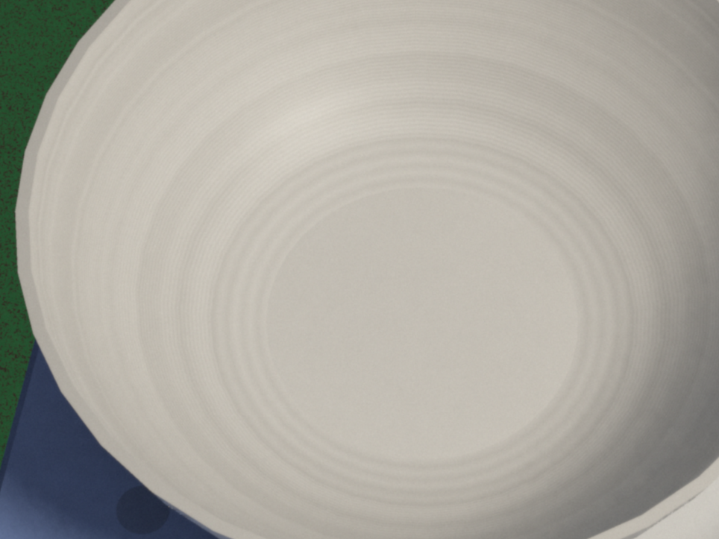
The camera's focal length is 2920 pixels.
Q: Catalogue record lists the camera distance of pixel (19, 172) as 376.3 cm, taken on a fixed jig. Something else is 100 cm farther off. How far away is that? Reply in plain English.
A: That comes to 476.3 cm.
